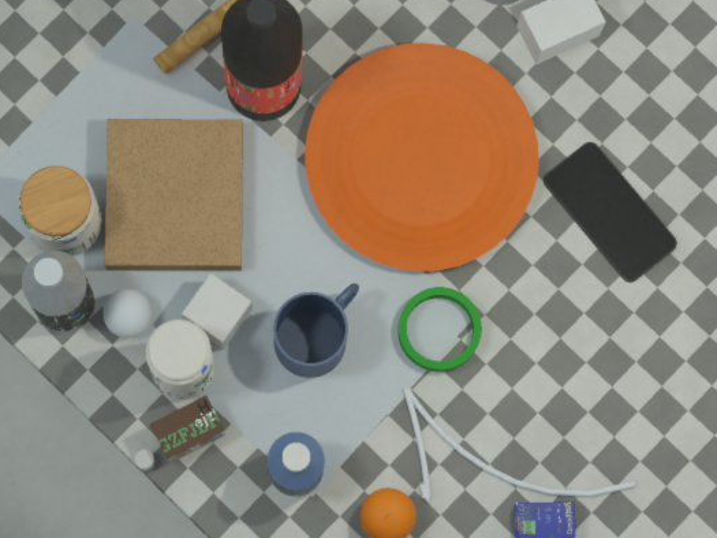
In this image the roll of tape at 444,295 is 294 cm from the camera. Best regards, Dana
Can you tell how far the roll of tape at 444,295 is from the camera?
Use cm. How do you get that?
Depth ≈ 294.0 cm, as given
No estimate is needed, so the answer is 294.0 cm.
